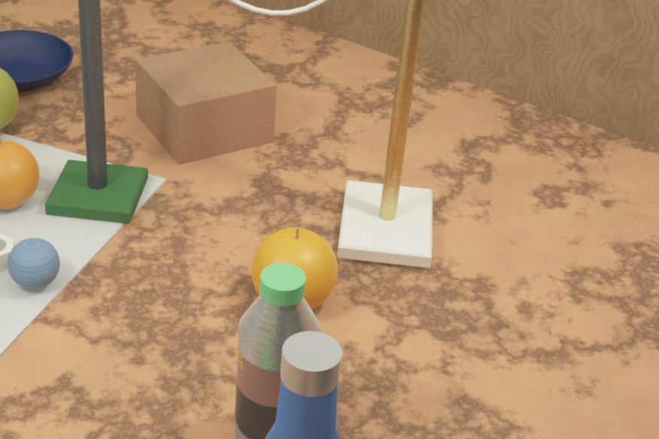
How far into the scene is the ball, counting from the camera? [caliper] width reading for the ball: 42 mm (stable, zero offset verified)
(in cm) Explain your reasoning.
True span ≈ 4.2 cm, as given
Endpoints: (7, 263), (59, 263)
Span in pixels = 59 − 7 = 52 px
Focal length ≈ 1140 px
Depth = focal length × true span / span in pixels = 1140 × 4.2 / 52 = 92.1 cm
